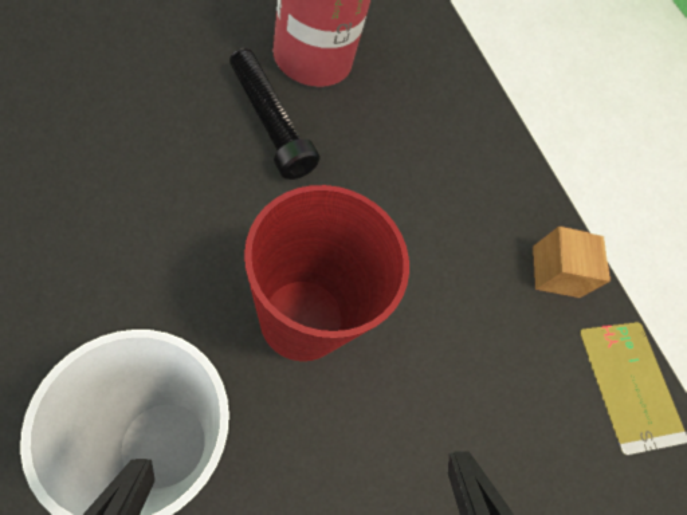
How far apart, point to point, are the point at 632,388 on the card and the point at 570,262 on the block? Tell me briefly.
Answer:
It comes to 0.101 m.
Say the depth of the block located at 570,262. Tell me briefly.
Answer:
0.344 m or so.
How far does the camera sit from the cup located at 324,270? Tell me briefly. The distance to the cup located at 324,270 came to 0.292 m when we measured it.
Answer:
The stated value is 0.292 m.
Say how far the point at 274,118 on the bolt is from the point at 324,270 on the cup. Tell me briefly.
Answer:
0.111 m
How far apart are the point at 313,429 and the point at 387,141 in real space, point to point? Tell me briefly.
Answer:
It comes to 0.209 m.
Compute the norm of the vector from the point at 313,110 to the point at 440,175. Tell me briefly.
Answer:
Straight line: 0.104 m.
